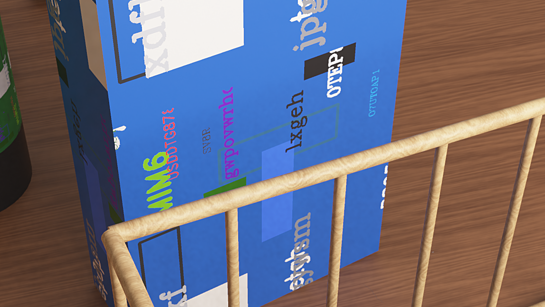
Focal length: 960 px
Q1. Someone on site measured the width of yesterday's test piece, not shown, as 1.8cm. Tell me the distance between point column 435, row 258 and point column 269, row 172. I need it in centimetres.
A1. Straight line: 13.6cm.

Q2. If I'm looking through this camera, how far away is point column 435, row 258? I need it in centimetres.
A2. 53.4cm or so.

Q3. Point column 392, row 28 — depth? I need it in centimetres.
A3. Maybe 43.7cm.

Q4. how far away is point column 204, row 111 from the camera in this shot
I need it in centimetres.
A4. Estimated at 40.3cm.

